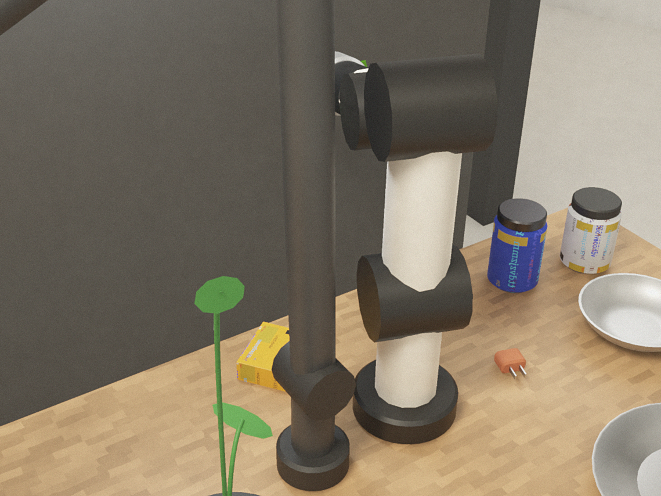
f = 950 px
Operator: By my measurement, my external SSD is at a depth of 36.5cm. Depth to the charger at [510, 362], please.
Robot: 113cm.
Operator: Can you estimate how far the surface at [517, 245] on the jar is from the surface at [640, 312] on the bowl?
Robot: 18.5cm.
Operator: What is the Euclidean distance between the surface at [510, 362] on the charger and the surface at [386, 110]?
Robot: 42.7cm.
